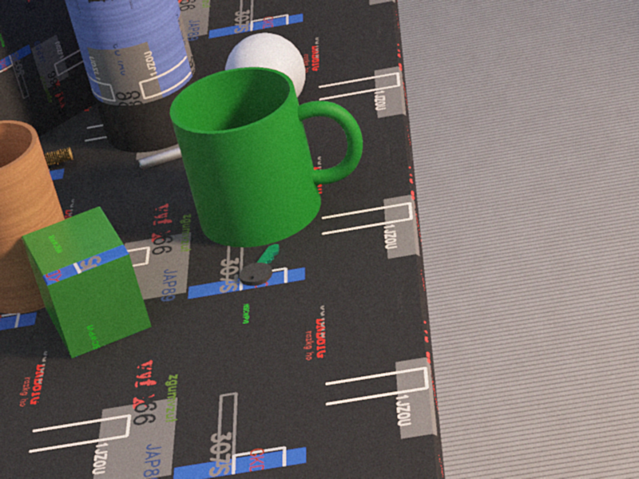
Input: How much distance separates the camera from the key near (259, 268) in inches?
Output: 47.5
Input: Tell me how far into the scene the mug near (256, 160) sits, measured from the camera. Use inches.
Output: 47.2
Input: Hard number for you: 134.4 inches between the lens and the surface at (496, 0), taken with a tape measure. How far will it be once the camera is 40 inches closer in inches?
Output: 94.4
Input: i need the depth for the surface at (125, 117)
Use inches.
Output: 53.1
